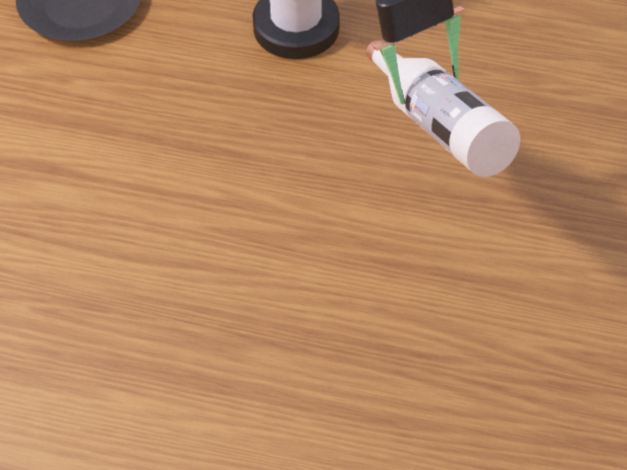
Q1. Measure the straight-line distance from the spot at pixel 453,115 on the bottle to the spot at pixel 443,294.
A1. 1 ft.

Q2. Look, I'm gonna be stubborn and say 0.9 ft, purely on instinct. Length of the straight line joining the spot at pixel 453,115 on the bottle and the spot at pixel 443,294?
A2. 1 ft.

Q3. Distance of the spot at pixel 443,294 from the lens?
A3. 5.5 ft.

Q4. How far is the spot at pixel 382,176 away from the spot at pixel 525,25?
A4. 1.3 ft.

